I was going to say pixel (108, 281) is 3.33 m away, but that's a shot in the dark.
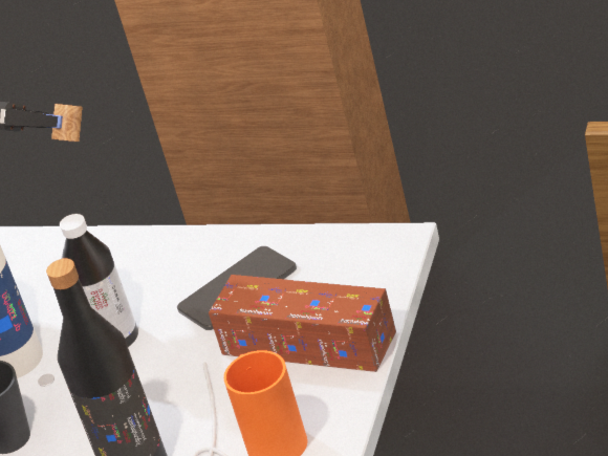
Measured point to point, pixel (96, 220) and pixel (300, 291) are 1.95 m apart.
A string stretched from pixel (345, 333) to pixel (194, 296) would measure 0.27 m.
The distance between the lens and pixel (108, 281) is 2.22 m.
